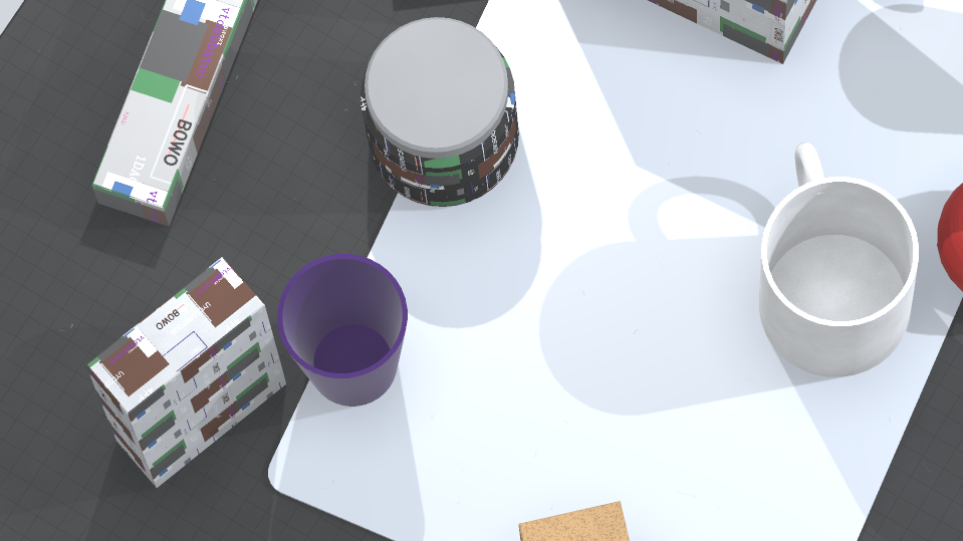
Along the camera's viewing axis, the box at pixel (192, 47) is 296 centimeters out.
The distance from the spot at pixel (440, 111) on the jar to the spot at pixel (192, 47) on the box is 18 centimeters.
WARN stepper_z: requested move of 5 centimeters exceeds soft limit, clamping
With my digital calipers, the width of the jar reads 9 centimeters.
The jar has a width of 9 centimeters.
